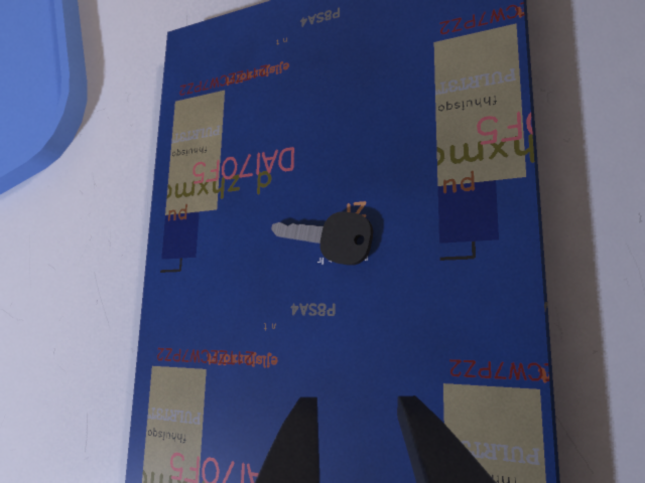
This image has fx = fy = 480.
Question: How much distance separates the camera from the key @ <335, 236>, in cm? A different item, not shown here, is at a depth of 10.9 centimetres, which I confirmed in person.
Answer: 17.6

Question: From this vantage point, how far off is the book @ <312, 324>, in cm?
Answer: 17.7

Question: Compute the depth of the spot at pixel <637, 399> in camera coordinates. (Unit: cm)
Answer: 14.2

